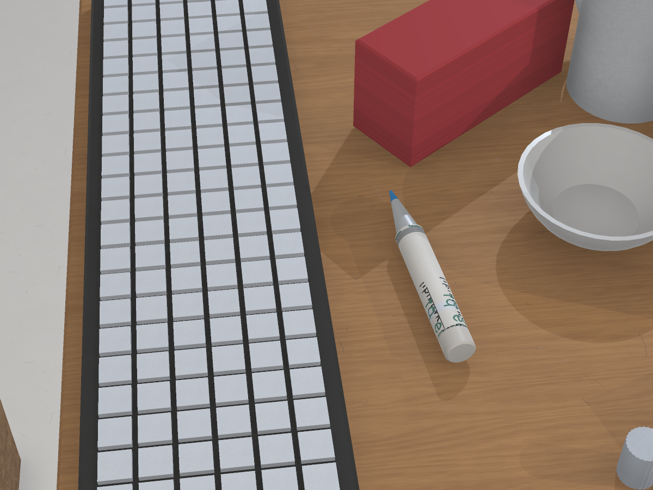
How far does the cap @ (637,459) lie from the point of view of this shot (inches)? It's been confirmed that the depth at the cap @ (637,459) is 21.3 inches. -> 21.3 inches
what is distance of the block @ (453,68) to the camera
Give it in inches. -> Around 26.8 inches
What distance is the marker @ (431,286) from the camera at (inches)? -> Around 24.6 inches
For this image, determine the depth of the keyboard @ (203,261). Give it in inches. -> Around 25.2 inches
